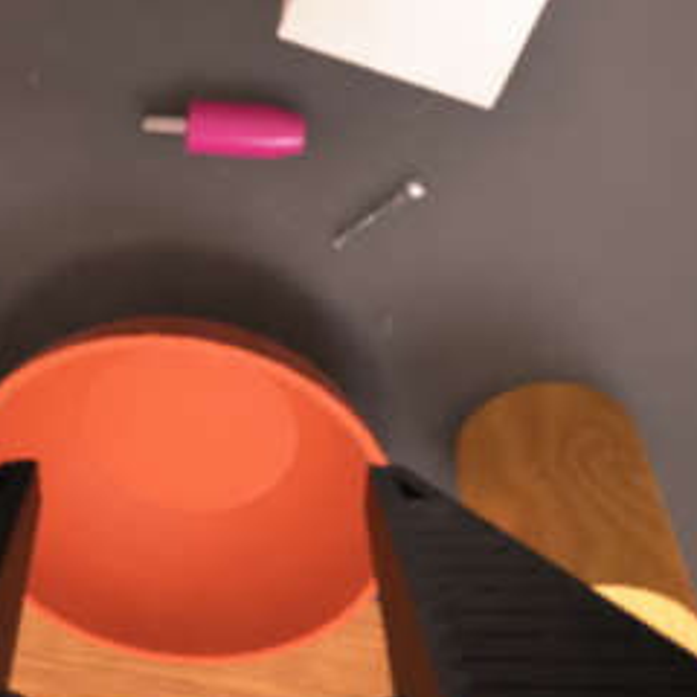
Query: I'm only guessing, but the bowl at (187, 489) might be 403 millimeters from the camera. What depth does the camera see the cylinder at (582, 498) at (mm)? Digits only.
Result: 255
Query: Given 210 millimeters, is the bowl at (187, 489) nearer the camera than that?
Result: no
